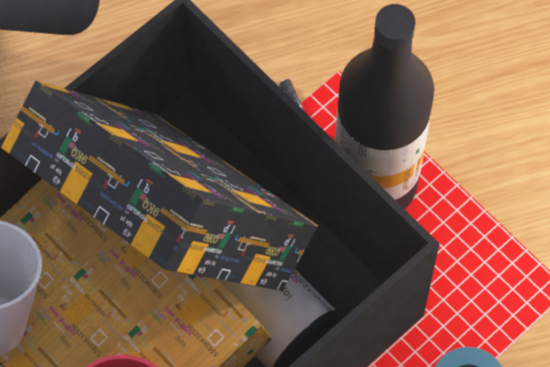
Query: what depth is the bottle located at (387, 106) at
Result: 160 centimeters.
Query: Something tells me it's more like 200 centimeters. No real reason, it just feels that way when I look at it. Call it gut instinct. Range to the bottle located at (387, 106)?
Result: 160 centimeters.
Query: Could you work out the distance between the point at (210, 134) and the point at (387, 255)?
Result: 22 centimeters.
